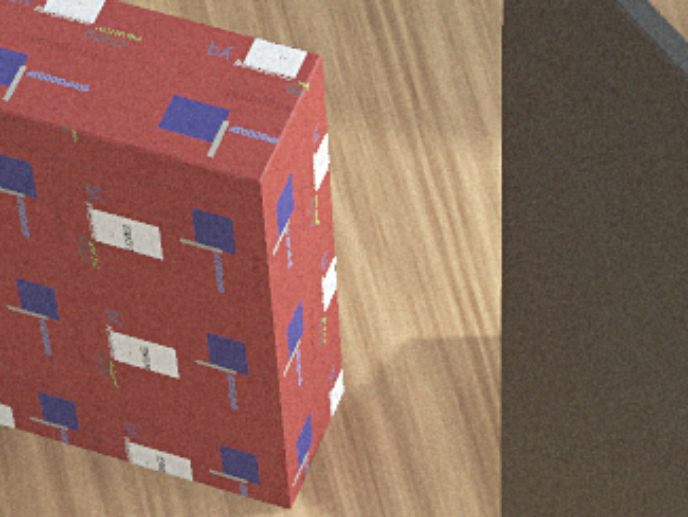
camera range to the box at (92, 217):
45.9 inches
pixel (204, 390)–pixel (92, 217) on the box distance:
3.8 inches
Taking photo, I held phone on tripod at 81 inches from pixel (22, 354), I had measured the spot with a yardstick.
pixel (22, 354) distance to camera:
81 inches
